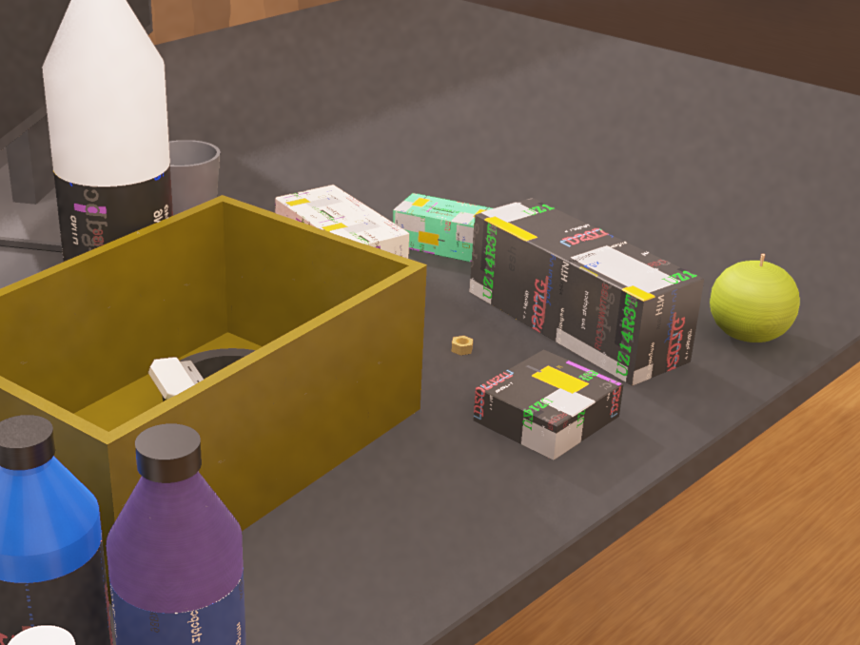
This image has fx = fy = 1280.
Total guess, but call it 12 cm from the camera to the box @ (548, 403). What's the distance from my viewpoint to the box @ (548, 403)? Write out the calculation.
Physical span ≈ 8.7 cm
Opposite edges: (491, 379), (602, 427)
Apparent span = √((602 − 491)² + (427 − 379)²) = 121 px
Depth = focal length × physical span ÷ apparent span = 1280 × 8.7 ÷ 121 = 92.0 cm
